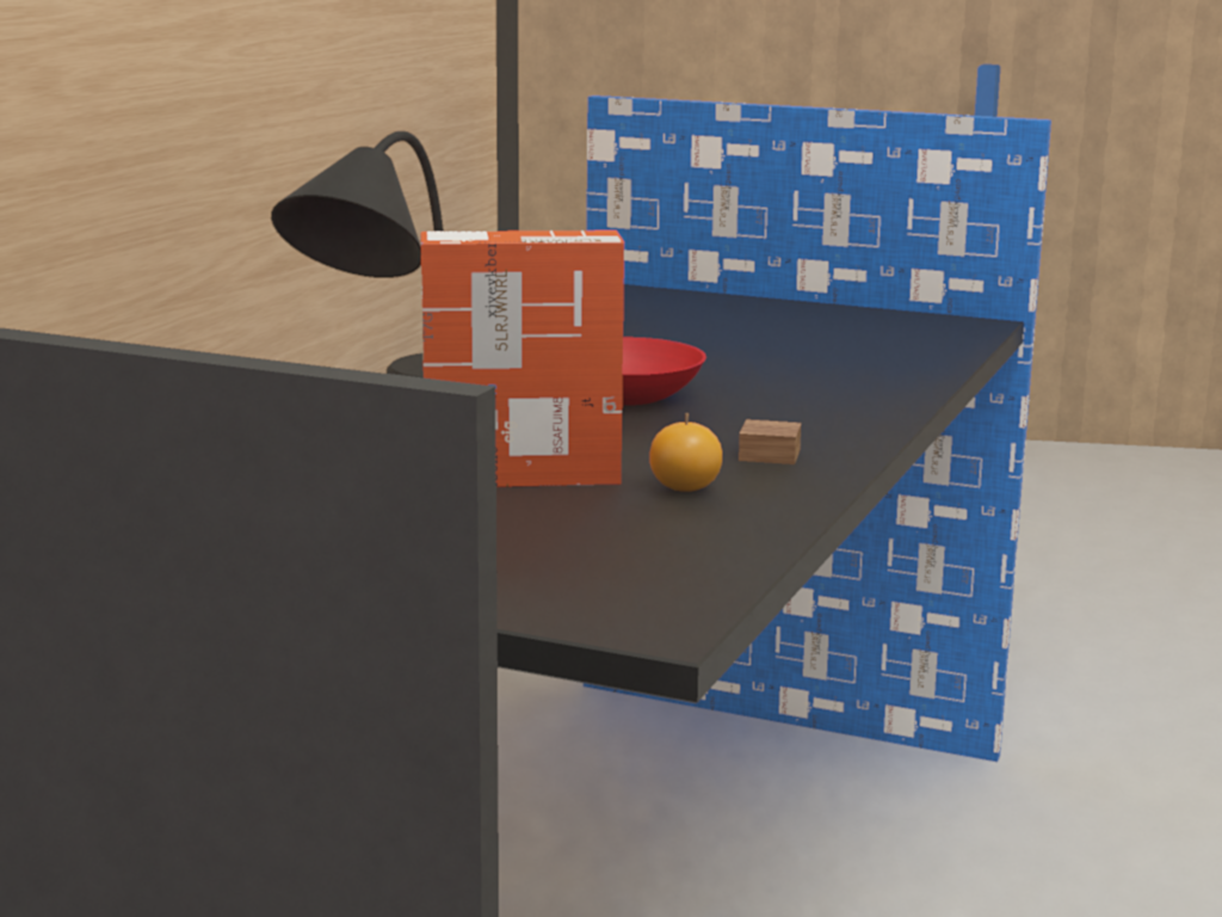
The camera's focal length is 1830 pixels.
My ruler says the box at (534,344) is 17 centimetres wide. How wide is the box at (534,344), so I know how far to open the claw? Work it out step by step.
Real size ≈ 17.0 cm (as stated)
Answer: 17.0 cm
